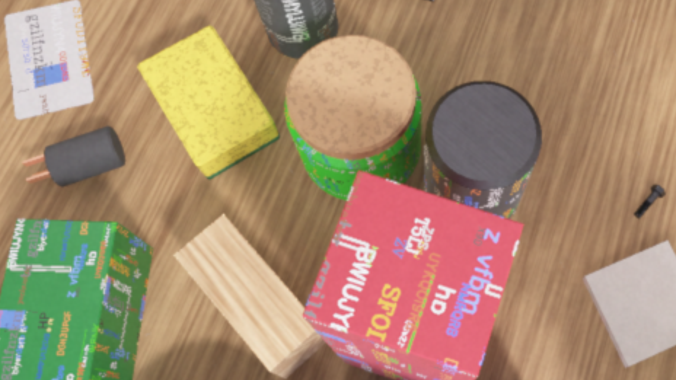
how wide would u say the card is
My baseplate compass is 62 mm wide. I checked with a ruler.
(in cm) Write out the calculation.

Distance from the camera ≈ 59.6 cm
Endpoints: (11, 64), (86, 54)
Span in pixels = sqrt((86 - 11)^2 + (64 - 54)^2) = 76 px
Focal length ≈ 820 px
Real span = distance from the camera * span in pixels / focal length = 59.6 * 76 / 820 = 5.5 cm
